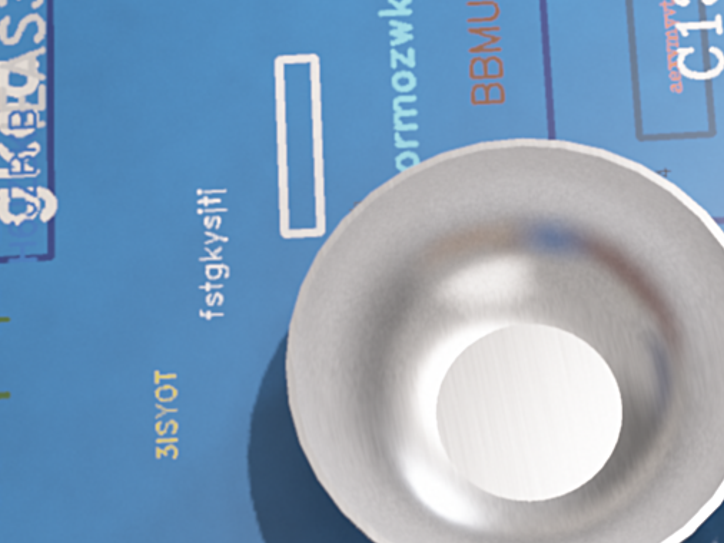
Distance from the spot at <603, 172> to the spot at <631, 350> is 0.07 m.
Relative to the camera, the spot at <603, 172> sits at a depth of 1.3 m.
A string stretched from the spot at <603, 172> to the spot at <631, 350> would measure 0.07 m.
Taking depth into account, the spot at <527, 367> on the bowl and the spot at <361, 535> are 0.09 m apart.
